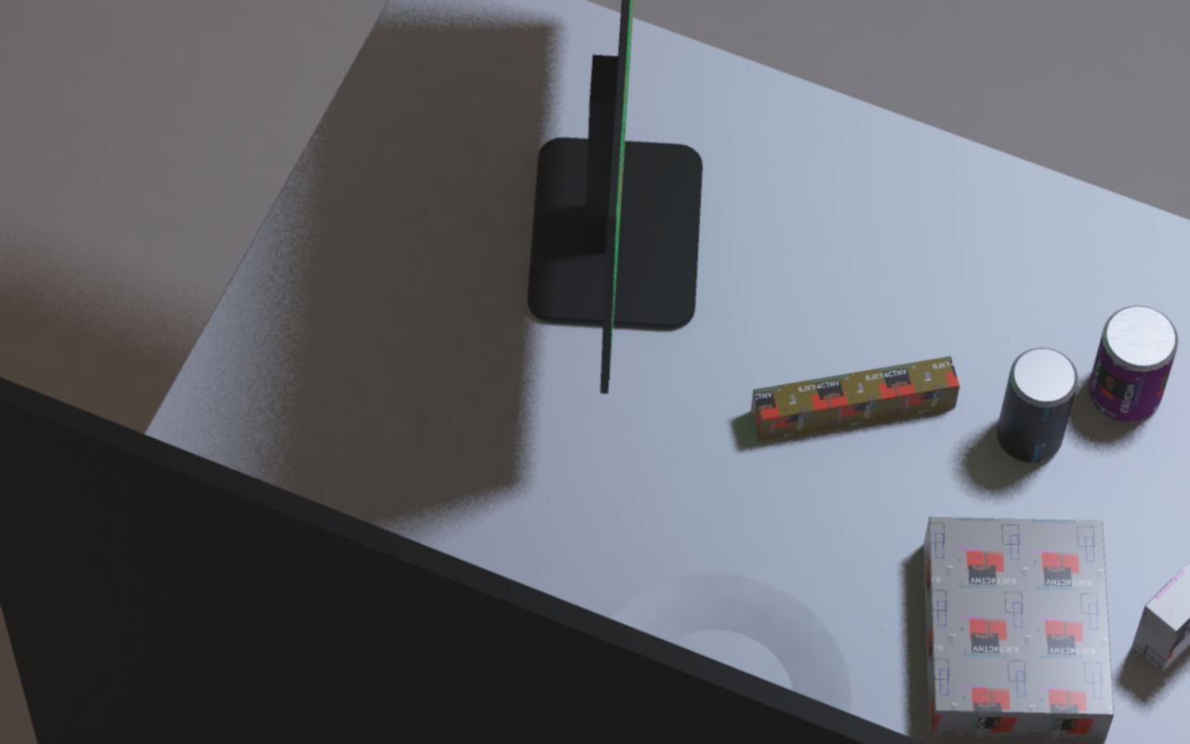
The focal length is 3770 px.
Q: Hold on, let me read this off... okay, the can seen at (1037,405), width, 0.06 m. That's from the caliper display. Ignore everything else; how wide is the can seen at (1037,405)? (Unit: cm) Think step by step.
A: Actual size: about 6.0 cm (from the question)
No estimate is needed, so the answer is 6.0 cm.
